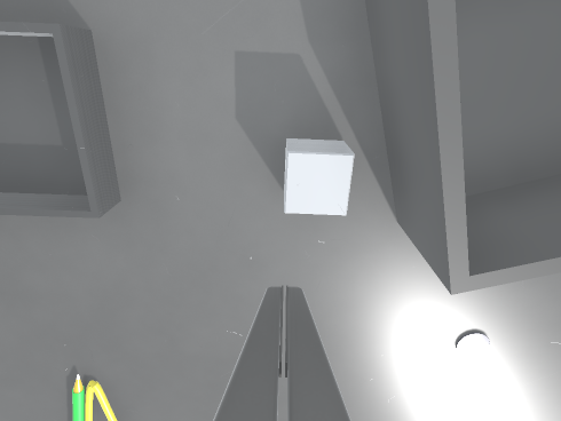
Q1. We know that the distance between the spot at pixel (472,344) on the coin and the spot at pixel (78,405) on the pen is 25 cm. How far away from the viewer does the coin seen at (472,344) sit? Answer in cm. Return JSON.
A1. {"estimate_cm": 19.4}

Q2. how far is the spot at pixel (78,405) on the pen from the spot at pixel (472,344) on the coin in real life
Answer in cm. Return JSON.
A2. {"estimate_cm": 25}

